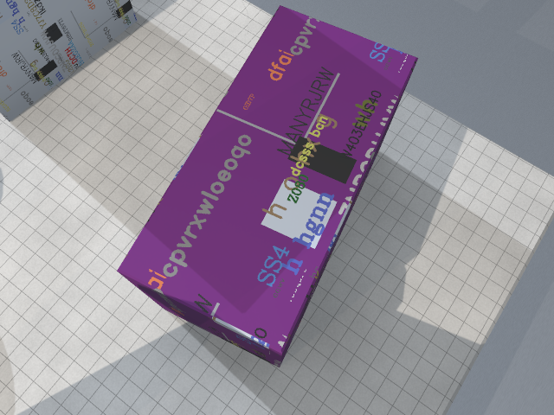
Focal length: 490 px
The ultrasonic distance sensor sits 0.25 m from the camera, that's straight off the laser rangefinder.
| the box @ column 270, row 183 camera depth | 0.17 m. |
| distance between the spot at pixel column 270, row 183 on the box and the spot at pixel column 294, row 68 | 0.049 m. |
